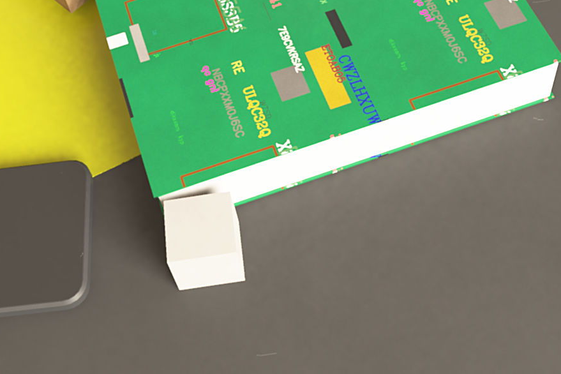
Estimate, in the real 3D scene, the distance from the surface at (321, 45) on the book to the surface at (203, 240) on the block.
That's roughly 11.4 centimeters.
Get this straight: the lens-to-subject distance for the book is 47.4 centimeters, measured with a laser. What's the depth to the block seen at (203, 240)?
42.3 centimeters from the camera.
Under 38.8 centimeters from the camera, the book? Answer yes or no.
no
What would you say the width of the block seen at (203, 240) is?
3.3 centimeters wide.
